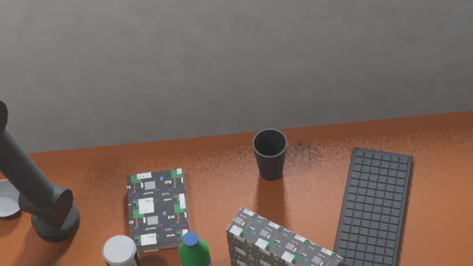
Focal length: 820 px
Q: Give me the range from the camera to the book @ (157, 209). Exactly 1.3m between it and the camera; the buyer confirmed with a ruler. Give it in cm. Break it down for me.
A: Depth = 130.0 cm (from the question)
There's nothing to calculate: the depth is 130.0 cm.
